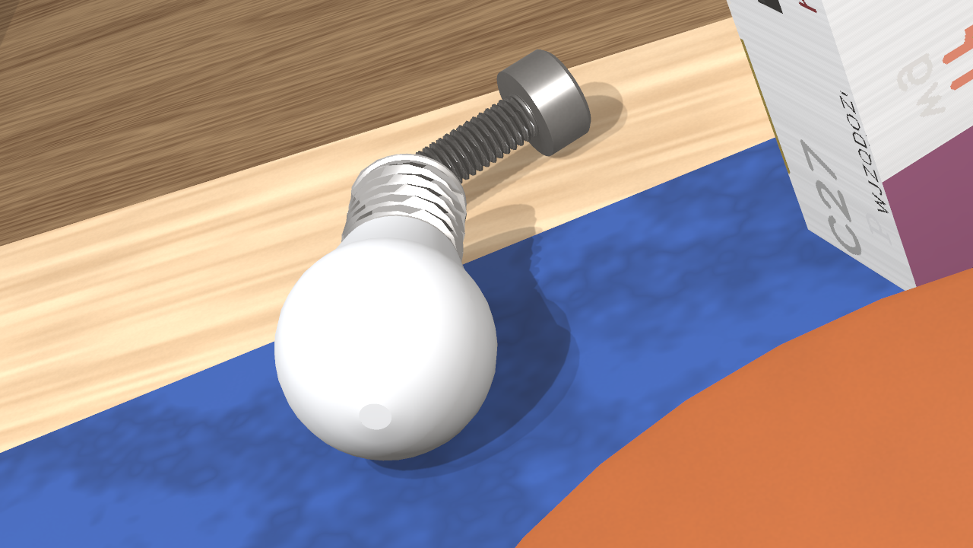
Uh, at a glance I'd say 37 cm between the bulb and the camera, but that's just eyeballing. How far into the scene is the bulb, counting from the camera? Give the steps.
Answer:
Actual size ≈ 4.0 cm
Opposite edges: (275, 334), (479, 288)
Apparent size = √((479 − 275)² + (334 − 288)²) = 209 px
Focal length ≈ 2240 px
Depth = focal length × actual size ÷ apparent size = 2240 × 4.0 ÷ 209 = 42.9 cm
